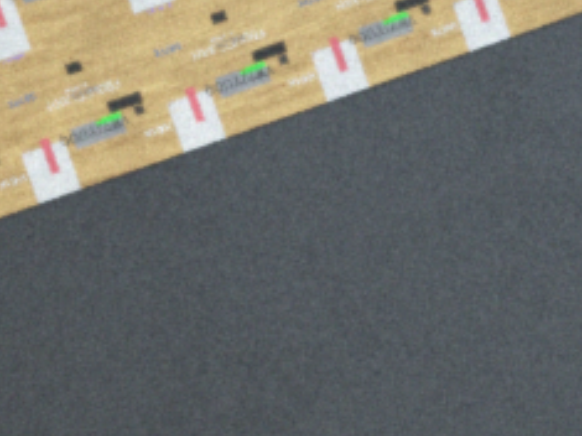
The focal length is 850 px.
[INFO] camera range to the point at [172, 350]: 35.6 centimeters
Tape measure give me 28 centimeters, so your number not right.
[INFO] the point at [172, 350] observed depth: 28 centimeters
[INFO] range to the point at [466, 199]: 29.3 centimeters
